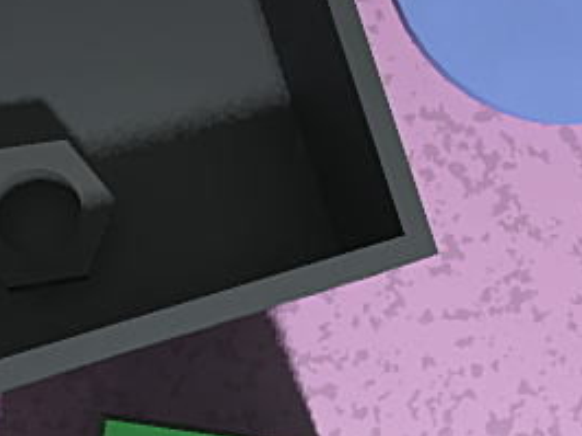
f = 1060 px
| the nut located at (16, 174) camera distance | 24.3 centimetres. |
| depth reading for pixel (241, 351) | 26.7 centimetres. |
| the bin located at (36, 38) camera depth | 26.5 centimetres. |
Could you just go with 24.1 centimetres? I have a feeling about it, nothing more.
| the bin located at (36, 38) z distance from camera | 26.5 centimetres. |
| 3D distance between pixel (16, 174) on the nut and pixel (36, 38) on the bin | 4.1 centimetres. |
